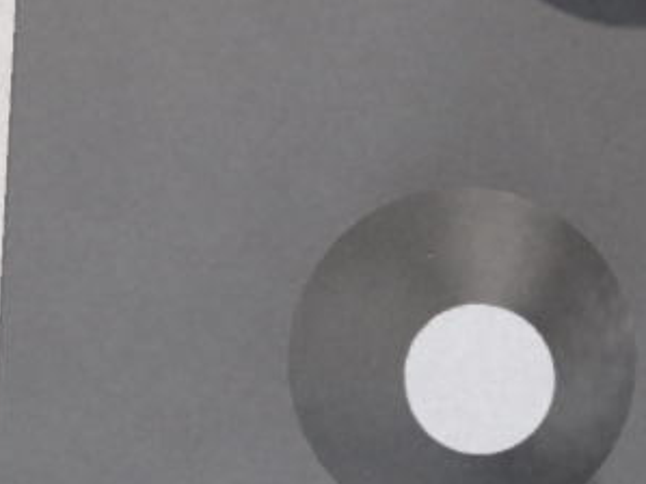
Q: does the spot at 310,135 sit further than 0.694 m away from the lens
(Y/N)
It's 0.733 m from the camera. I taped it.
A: Y
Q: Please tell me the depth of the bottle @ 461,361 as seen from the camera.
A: The depth is 0.365 m.
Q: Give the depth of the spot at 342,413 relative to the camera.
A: 0.43 m.
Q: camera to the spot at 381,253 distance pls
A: That's 0.435 m.
